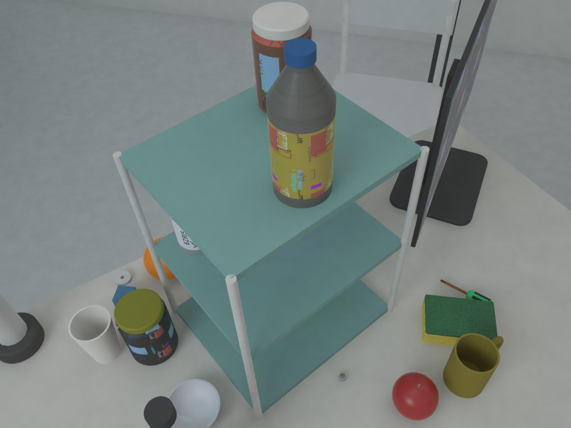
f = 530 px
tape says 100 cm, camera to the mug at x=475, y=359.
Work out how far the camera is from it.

The mug at x=475, y=359 has a depth from the camera of 100 cm.

